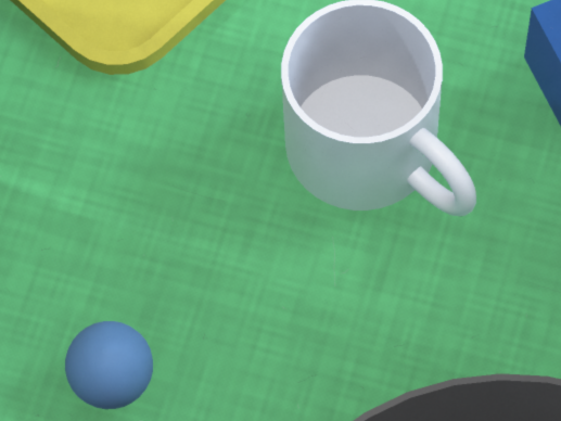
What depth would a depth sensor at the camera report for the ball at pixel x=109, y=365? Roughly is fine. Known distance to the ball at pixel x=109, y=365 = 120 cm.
120 cm

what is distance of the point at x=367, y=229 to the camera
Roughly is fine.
127 cm

